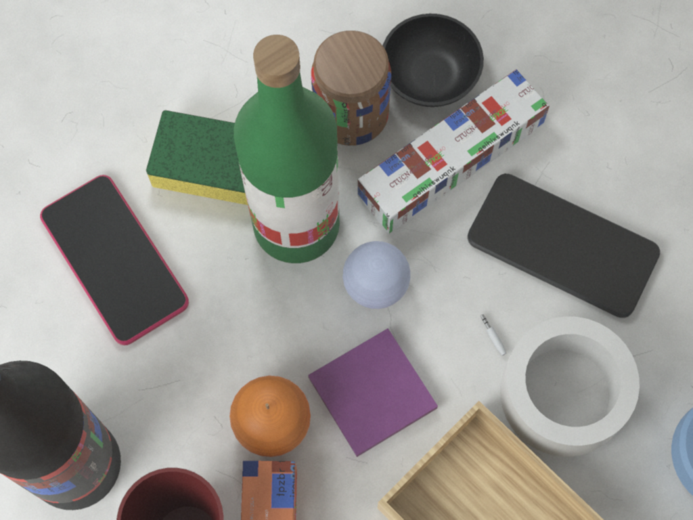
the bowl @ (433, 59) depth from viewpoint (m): 1.139
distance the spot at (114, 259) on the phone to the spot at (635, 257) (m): 0.446
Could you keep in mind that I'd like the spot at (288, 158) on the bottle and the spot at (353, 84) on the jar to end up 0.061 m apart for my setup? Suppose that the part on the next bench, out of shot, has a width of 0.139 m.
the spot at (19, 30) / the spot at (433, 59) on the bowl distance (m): 0.383
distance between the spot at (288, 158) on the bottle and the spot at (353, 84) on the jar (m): 0.163
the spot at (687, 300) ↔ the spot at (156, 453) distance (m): 0.465
